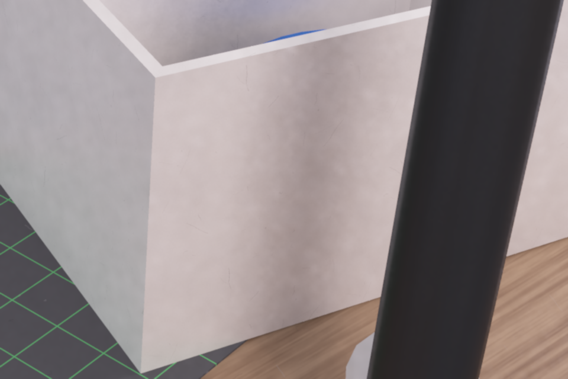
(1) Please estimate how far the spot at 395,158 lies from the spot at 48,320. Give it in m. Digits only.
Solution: 0.25
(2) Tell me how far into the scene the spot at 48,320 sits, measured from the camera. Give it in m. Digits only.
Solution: 1.072
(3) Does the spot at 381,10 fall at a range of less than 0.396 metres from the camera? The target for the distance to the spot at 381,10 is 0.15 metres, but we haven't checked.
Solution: No.
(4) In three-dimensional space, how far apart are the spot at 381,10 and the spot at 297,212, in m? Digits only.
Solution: 0.346
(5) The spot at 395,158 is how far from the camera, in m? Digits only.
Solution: 1.053
